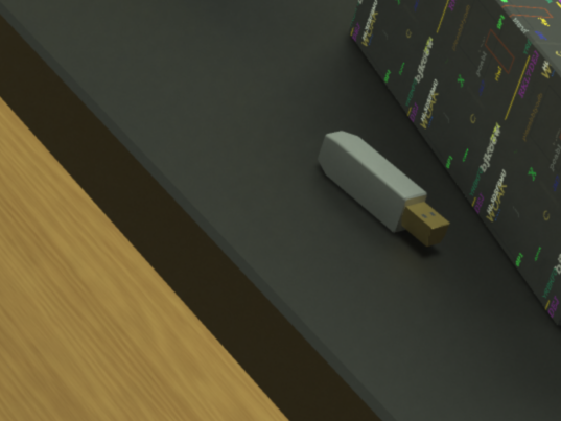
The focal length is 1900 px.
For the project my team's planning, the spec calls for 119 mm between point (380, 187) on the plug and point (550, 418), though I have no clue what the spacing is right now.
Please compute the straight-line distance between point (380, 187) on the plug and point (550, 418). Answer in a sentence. In the real scene, point (380, 187) on the plug and point (550, 418) are separated by 96 mm, point to point.
